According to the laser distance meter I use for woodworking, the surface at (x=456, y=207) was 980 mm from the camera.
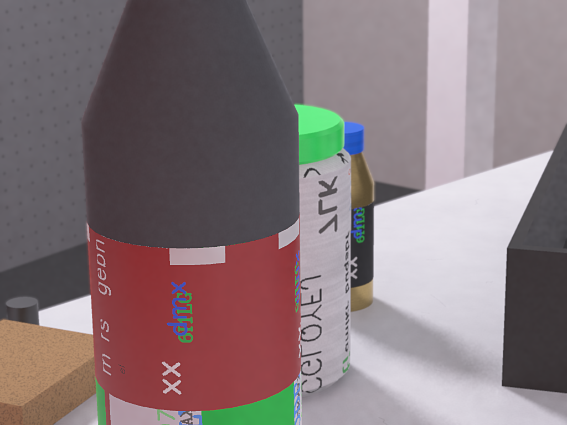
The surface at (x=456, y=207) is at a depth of 980 mm.
